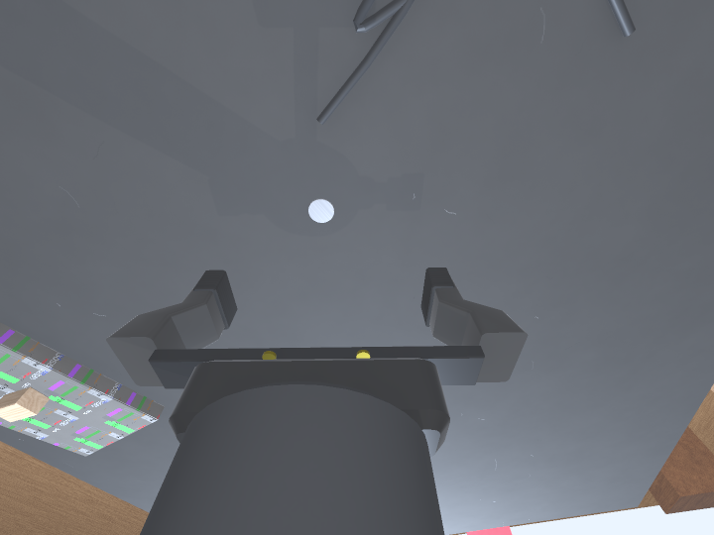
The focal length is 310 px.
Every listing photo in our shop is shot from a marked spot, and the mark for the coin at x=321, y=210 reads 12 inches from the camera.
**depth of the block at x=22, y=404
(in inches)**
about 15.7 inches

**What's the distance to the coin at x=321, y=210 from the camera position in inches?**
12 inches

